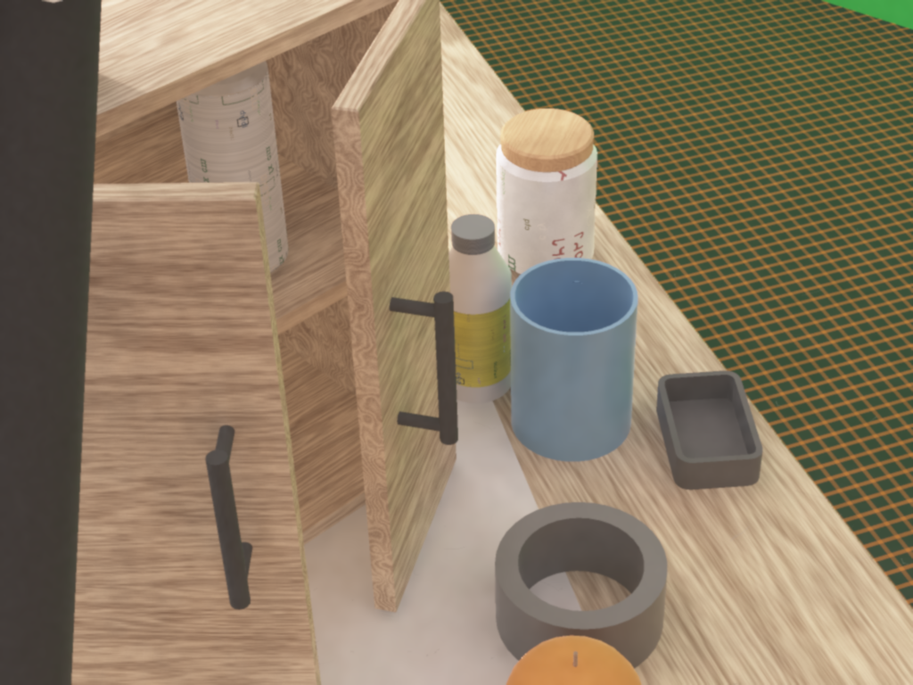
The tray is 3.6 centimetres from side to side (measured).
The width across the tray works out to 3.6 centimetres.
